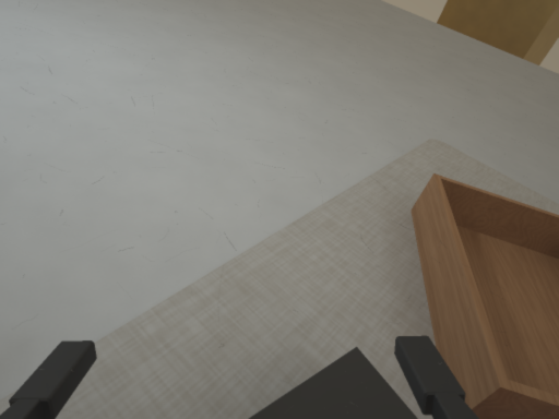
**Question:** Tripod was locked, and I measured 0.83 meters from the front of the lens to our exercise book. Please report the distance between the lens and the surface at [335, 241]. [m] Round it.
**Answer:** 0.25

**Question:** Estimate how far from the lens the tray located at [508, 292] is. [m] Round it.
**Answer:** 0.25

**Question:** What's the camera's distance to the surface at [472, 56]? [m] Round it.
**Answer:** 1.02

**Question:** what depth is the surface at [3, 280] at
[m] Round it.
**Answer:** 0.17

